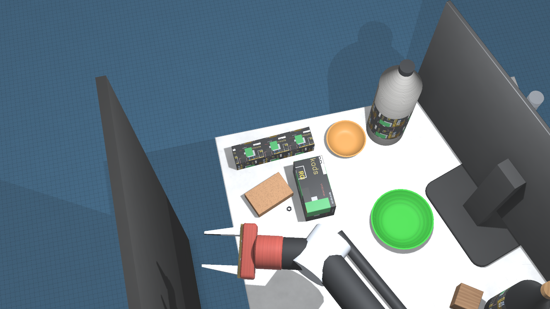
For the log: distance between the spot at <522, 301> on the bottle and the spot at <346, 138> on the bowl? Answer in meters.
0.54 m.
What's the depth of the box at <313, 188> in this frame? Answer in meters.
1.54 m.
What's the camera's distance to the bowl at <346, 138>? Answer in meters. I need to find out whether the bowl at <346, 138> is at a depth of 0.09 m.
1.65 m.
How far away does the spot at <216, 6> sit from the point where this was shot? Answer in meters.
2.82 m.
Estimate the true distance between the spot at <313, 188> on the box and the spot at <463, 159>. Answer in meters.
0.33 m.
